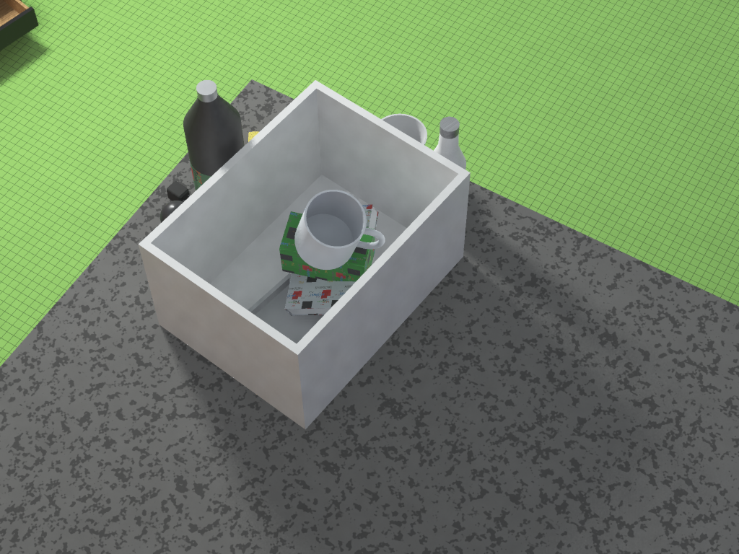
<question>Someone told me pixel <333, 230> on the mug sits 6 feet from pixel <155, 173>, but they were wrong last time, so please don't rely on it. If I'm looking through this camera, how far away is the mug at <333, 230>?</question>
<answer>~6.7 feet</answer>
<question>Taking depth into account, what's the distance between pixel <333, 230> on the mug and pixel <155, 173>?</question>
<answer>~4.9 feet</answer>
